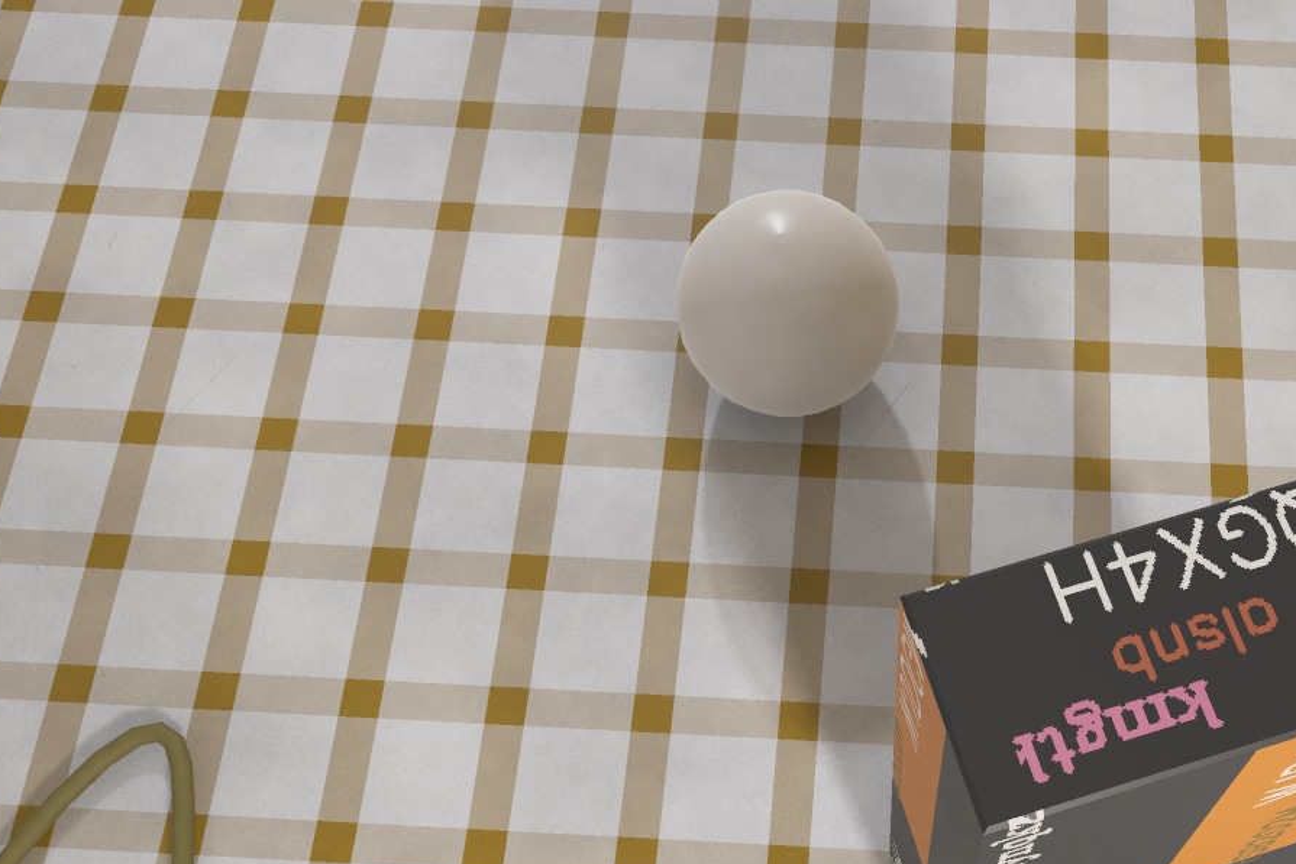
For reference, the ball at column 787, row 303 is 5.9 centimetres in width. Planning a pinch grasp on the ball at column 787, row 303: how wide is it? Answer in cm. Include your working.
Physical size = 5.9 cm (your figure)
There's nothing to calculate: the width is 5.9 cm.
